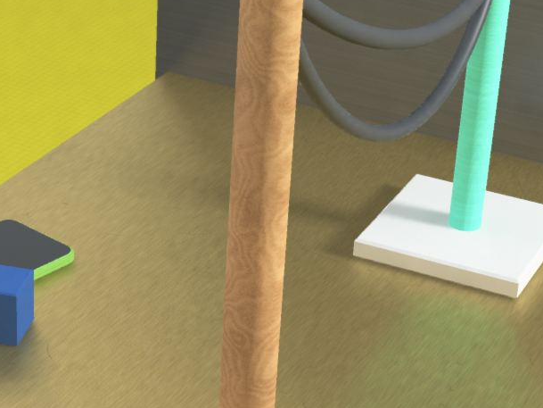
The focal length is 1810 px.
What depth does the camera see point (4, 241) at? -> ~1243 mm
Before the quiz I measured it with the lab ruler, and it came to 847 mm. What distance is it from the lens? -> 847 mm
